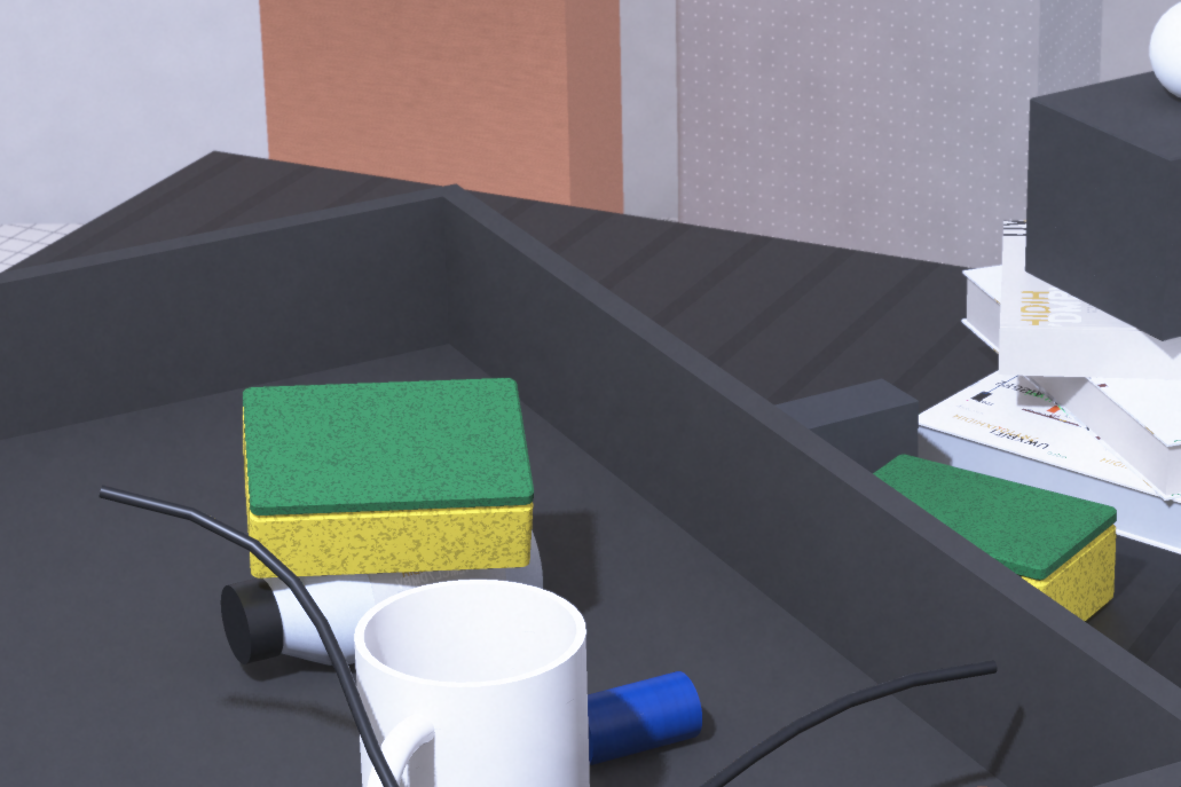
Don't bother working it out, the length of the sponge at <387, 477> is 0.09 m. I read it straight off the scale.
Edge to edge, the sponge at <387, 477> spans 0.06 m.
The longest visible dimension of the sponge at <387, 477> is 0.09 m.
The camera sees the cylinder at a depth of 1.05 m.
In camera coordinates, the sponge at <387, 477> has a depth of 1.08 m.
